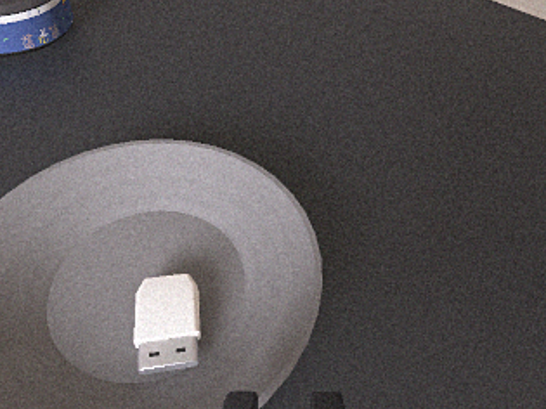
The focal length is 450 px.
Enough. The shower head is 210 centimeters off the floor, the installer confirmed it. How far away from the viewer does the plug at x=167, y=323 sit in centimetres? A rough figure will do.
18 centimeters
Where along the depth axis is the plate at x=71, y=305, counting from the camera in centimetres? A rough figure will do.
20 centimeters
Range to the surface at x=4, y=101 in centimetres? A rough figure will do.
28 centimeters
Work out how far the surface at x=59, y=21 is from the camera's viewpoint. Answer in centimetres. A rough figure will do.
32 centimeters
